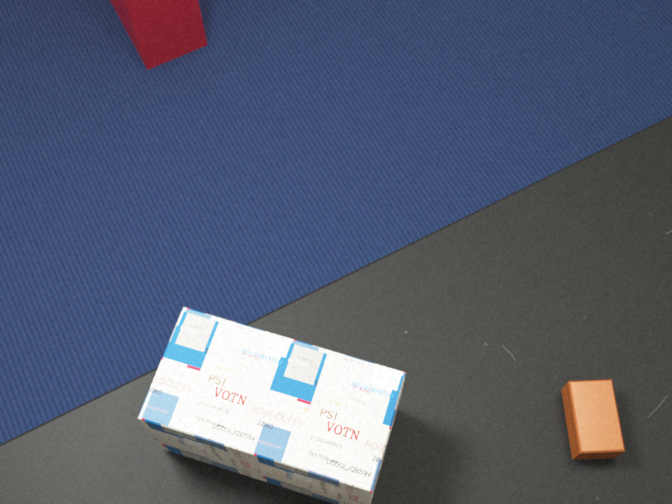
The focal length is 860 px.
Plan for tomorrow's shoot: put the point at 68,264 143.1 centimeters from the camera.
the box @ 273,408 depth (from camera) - 44.9 centimeters
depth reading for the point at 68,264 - 142.4 centimeters
